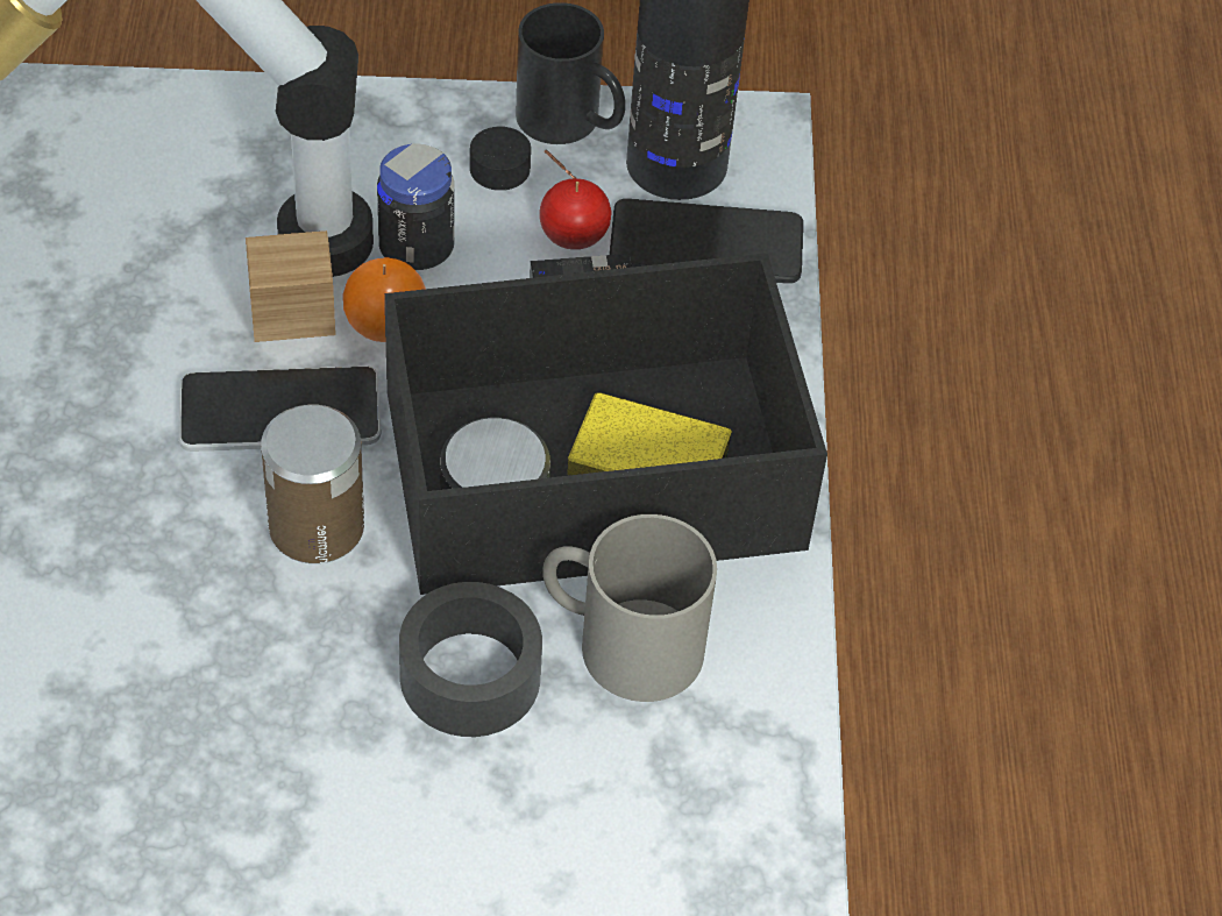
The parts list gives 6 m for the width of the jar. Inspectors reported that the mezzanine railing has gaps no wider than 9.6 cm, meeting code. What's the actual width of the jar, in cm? 6 m can't be right. It looks like about 6 cm.
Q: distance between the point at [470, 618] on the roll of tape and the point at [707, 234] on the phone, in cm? 45 cm
